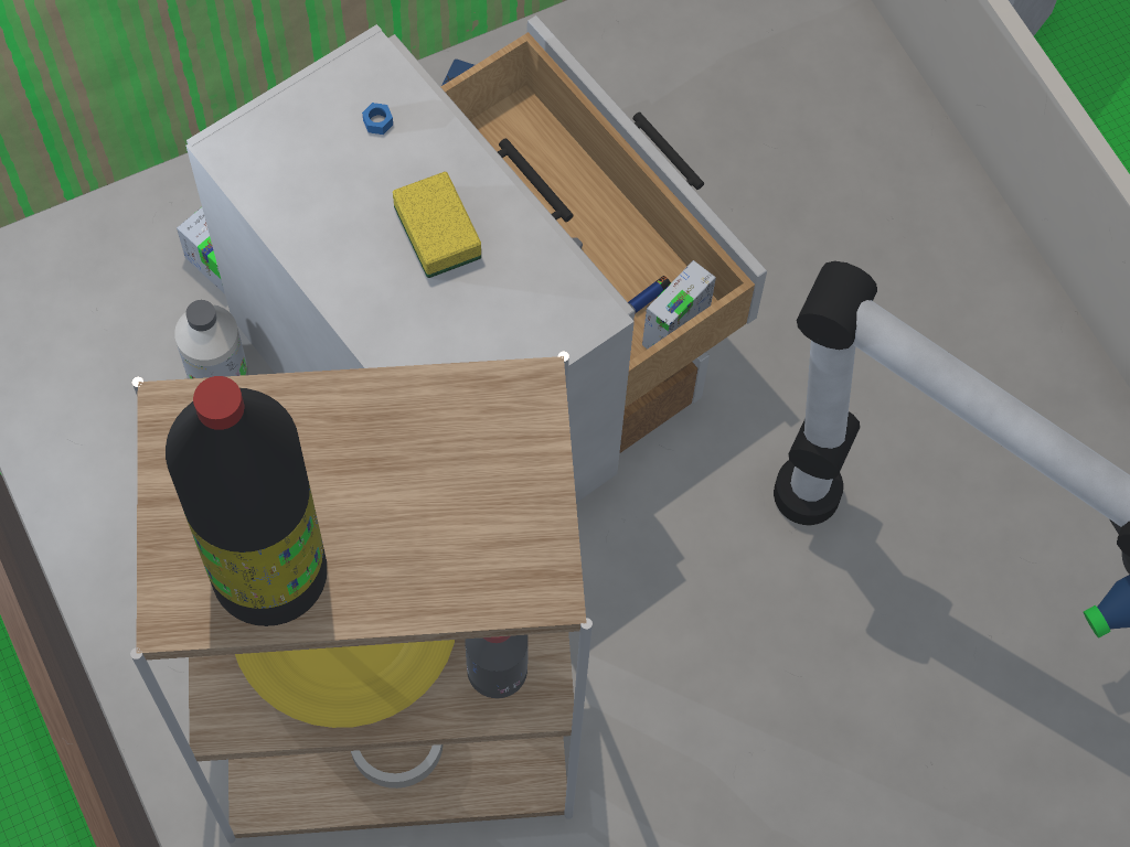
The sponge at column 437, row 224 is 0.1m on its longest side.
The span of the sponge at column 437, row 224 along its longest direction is 0.1m.
